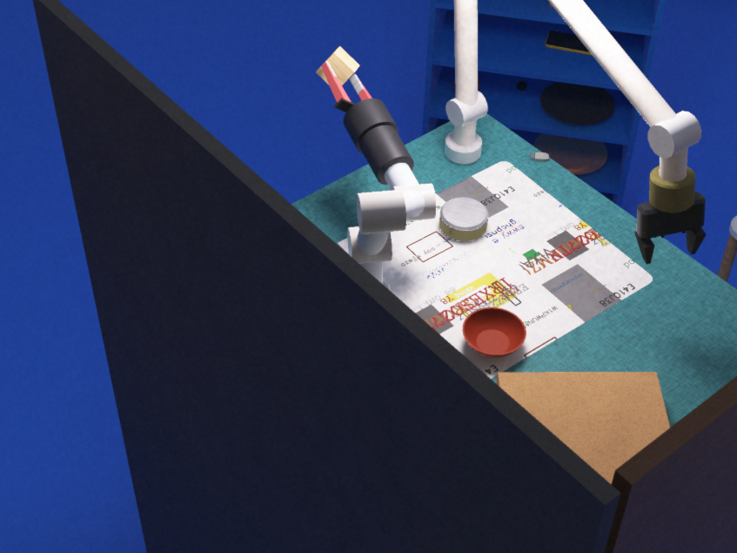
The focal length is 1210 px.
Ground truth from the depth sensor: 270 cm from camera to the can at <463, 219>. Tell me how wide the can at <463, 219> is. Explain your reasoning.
Depth ≈ 270.0 cm (your figure)
Edges: (439, 219), (487, 219)
Span in pixels = 487 − 439 = 48 px
Real span = depth × span in pixels / focal length = 270.0 × 48 / 1210 = 10.7 cm
